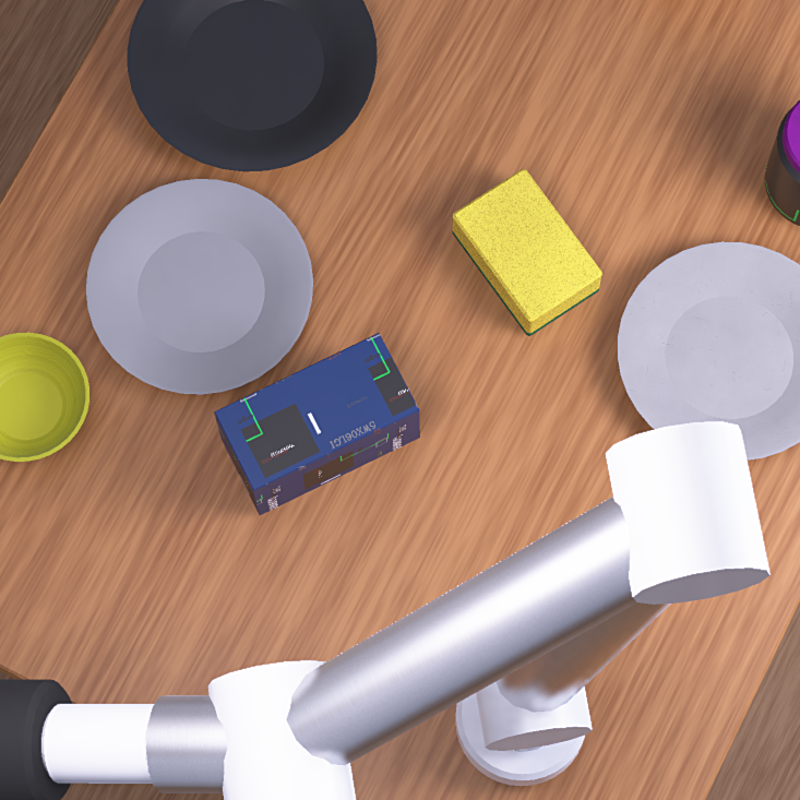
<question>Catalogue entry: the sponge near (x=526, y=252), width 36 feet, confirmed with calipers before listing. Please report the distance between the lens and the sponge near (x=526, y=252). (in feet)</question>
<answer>6.7 feet</answer>
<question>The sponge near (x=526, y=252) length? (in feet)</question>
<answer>0.4 feet</answer>
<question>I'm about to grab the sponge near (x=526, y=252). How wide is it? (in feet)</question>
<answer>36 feet can't be right. It looks like about 0.2 feet.</answer>
